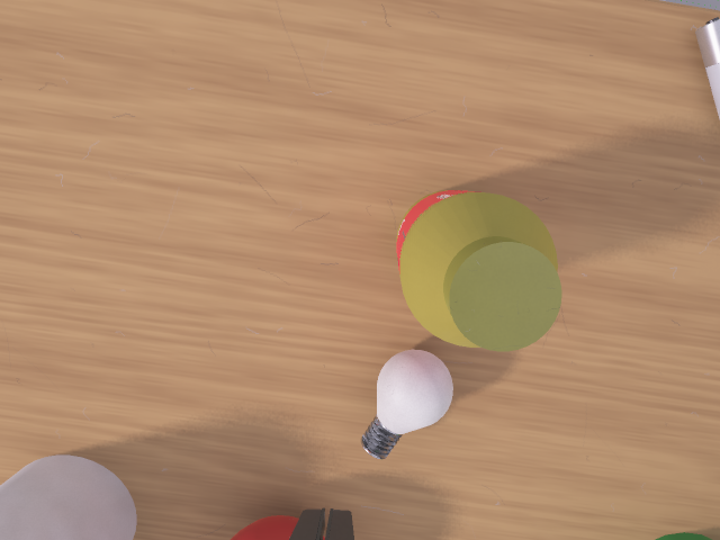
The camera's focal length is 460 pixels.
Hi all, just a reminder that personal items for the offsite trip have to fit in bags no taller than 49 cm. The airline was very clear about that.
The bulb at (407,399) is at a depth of 21.1 cm.
